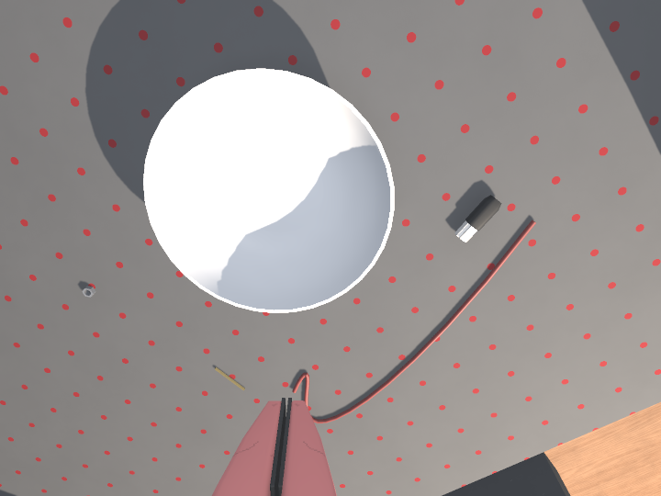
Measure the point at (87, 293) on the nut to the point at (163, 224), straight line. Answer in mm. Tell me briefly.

148 mm

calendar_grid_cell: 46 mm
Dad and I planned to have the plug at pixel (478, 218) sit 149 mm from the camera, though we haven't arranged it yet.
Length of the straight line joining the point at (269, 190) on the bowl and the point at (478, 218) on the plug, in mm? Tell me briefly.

Around 185 mm, point to point.

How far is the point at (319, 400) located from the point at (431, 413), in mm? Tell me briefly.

~128 mm

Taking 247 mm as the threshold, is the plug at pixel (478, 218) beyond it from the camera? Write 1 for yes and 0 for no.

1

